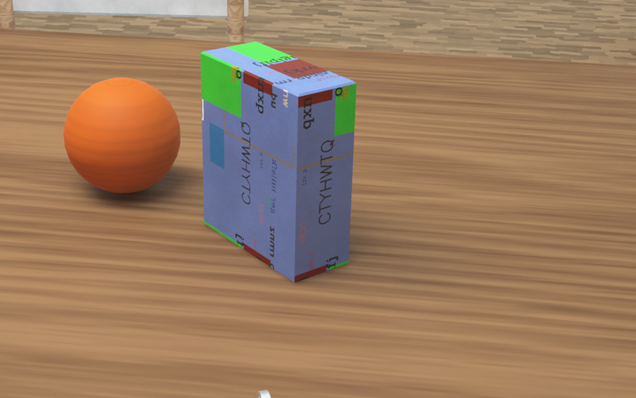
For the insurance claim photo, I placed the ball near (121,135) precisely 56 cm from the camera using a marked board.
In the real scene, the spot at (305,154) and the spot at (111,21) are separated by 388 cm, point to point.
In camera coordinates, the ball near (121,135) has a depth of 56 cm.
